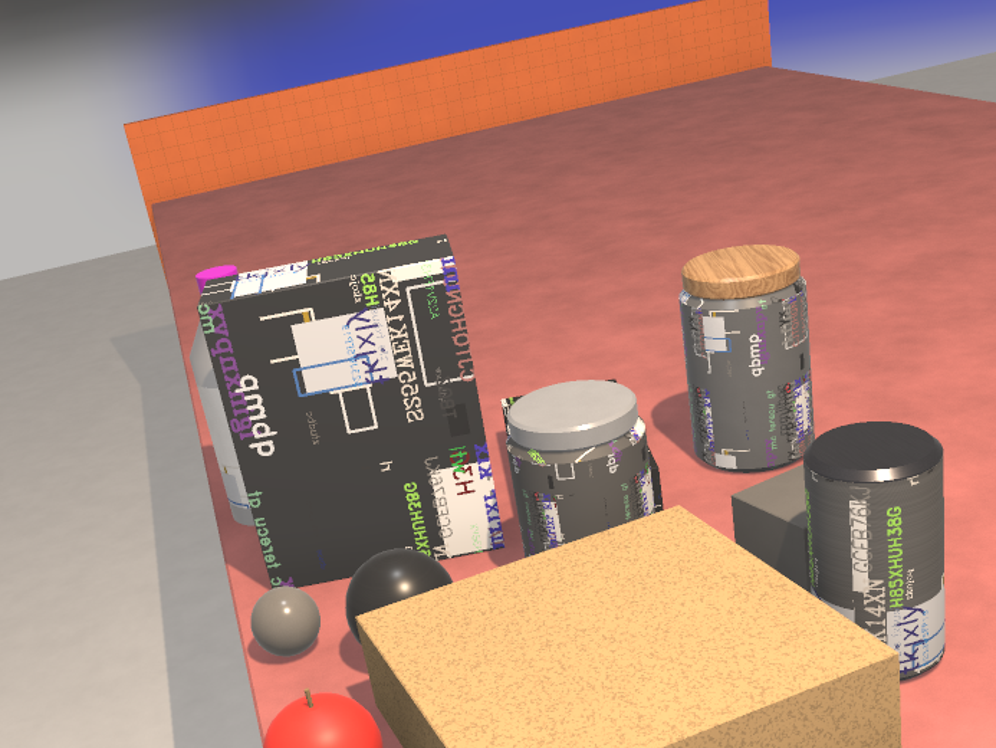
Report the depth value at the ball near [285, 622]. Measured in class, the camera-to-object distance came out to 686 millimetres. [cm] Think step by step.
Distance ~ 68.6 cm, as given
There's nothing to calculate: the depth is 68.6 cm.
